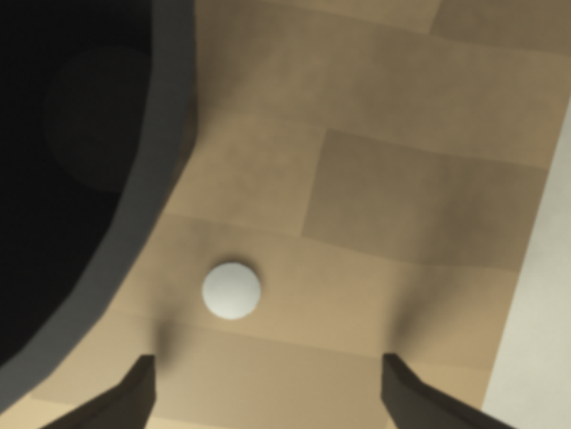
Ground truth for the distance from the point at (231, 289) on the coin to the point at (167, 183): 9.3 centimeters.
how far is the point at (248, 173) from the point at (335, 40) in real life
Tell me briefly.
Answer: Straight line: 4.1 centimeters.
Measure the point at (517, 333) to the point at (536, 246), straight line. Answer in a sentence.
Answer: It comes to 2.6 centimeters.
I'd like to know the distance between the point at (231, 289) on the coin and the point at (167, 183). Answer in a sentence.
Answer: The stated value is 9.3 centimeters.
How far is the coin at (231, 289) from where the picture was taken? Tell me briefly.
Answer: 11.3 centimeters.
